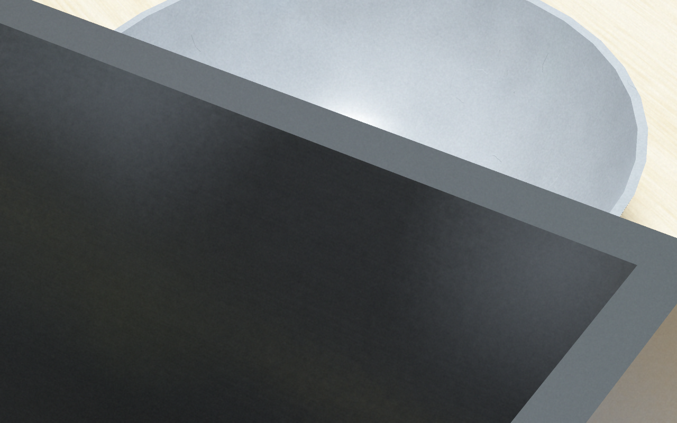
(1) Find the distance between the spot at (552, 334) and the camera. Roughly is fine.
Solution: Roughly 13 inches from the viewpoint.
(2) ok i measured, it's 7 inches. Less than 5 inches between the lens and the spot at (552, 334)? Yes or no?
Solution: no
